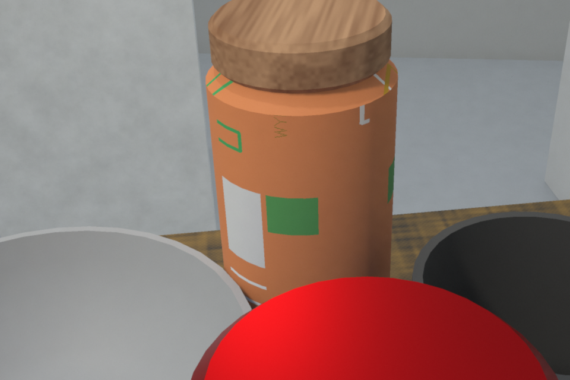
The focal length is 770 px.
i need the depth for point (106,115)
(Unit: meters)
Looks like 1.422 meters.

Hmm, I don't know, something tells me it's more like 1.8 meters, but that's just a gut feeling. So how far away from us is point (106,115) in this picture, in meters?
Somewhere near 1.422 meters.

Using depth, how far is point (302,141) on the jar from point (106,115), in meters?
~1.249 meters

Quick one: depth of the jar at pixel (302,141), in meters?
It's roughly 0.225 meters from the lens.

